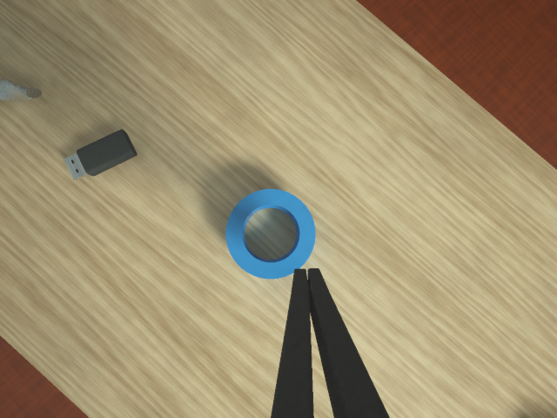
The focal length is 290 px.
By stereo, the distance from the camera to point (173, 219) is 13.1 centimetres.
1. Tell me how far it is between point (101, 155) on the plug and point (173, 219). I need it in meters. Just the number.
0.041
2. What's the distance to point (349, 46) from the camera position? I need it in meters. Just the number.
0.142
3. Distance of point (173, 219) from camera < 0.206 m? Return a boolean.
True
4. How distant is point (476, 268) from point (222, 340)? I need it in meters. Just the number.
0.12
